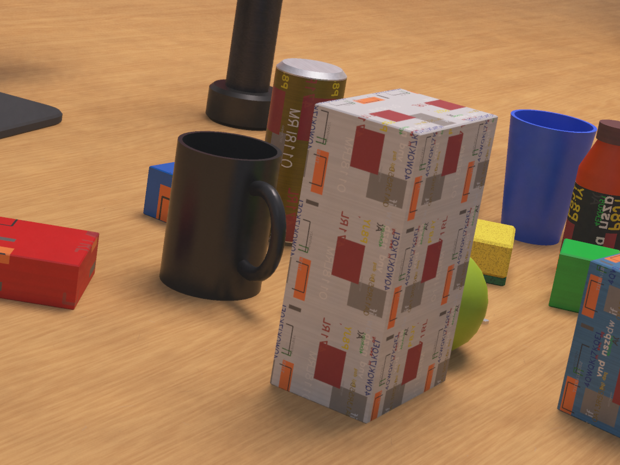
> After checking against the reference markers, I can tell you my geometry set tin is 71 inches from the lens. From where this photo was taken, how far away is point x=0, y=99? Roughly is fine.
About 53 inches from the camera.
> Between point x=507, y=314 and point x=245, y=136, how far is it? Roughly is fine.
The distance is about 9 inches.
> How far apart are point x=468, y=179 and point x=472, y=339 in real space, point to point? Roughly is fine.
Somewhere around 7 inches.
